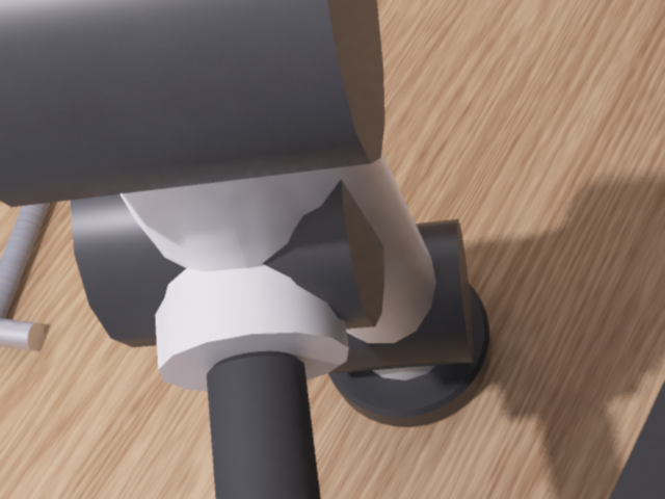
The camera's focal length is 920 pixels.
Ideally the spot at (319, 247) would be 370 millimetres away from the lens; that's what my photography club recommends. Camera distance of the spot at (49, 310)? It's 896 millimetres away.
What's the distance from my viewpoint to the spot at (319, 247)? 372 millimetres.
